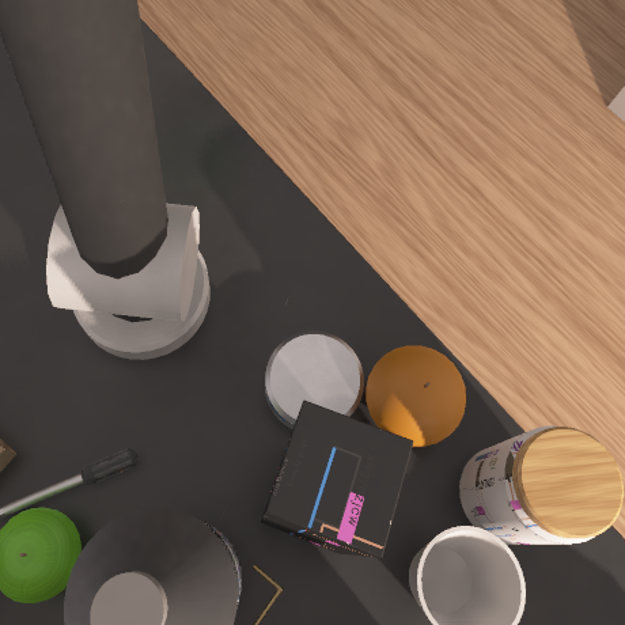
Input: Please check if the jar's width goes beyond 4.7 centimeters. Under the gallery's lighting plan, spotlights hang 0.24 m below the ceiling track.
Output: Yep
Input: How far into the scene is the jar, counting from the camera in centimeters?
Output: 47.9
